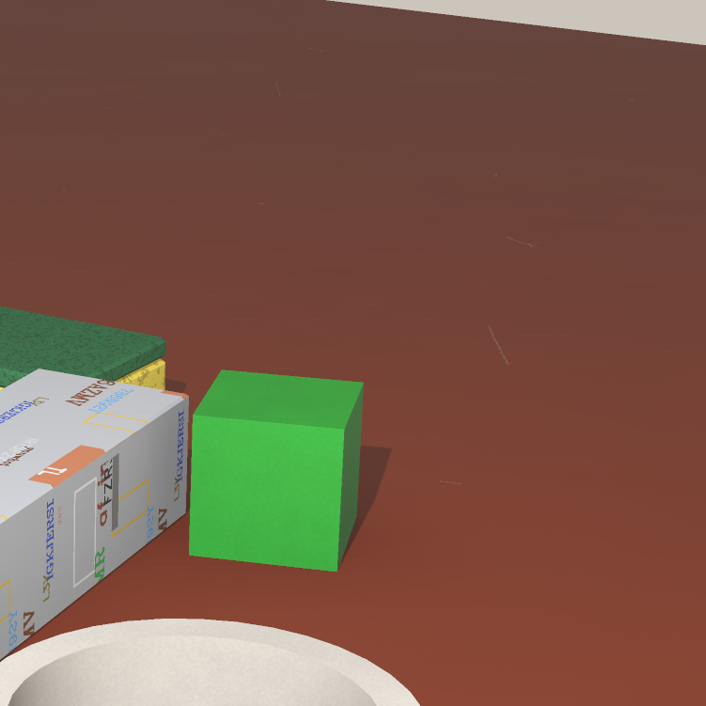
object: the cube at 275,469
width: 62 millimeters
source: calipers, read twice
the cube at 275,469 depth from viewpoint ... 715 millimeters
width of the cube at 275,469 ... 62 millimeters
